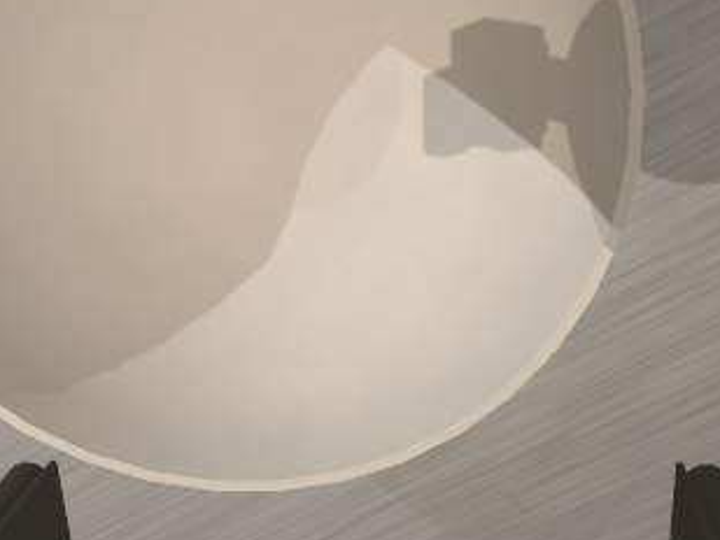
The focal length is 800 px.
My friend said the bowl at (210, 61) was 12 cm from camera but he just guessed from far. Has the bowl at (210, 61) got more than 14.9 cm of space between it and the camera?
Yep
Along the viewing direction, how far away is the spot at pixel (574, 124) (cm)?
~19.2 cm
